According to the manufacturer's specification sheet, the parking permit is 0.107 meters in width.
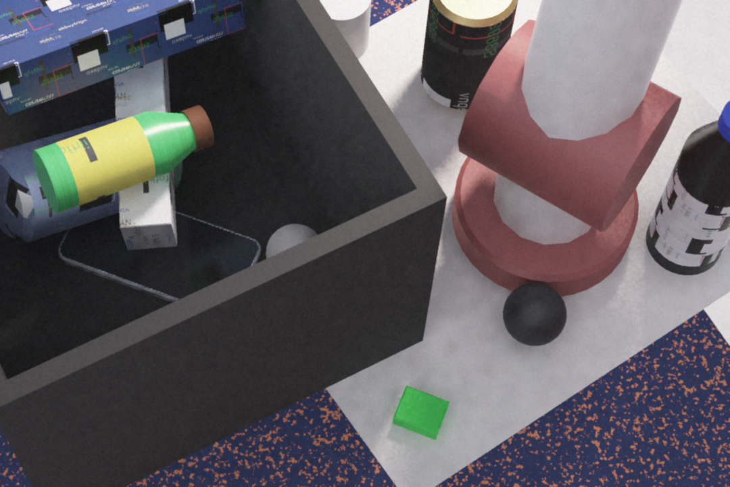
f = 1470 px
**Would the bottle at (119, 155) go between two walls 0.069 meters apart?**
yes

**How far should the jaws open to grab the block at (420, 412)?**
Width-wise, the block at (420, 412) comes in at 0.034 meters.

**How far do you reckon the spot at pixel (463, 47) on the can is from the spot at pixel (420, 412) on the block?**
As the crow flies, the spot at pixel (463, 47) on the can to the spot at pixel (420, 412) on the block is 0.277 meters.

